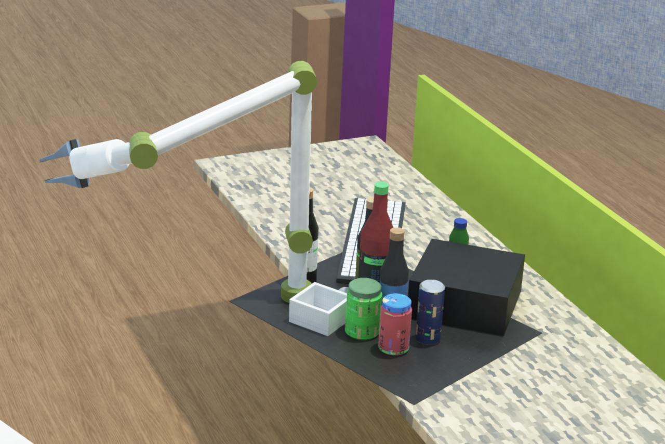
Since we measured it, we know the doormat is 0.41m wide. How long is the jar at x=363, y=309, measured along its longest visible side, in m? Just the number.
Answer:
0.13
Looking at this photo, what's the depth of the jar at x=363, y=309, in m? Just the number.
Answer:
2.94
